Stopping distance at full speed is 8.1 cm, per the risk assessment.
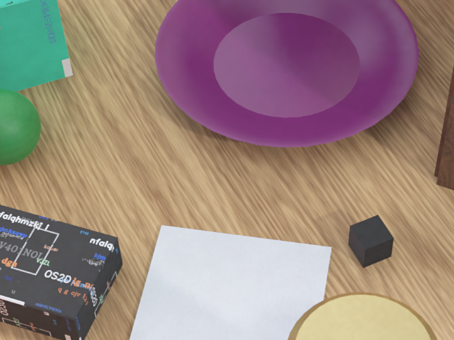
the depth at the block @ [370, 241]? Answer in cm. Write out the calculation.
Real span ≈ 2.5 cm
Endpoints: (351, 249), (390, 233)
Apparent span = sqrt((390 - 351)^2 + (249 - 233)^2) = 42 px
Focal length ≈ 1100 px
Distance from the camera = focal length * real span / apparent span = 1100 * 2.5 / 42 = 65.5 cm
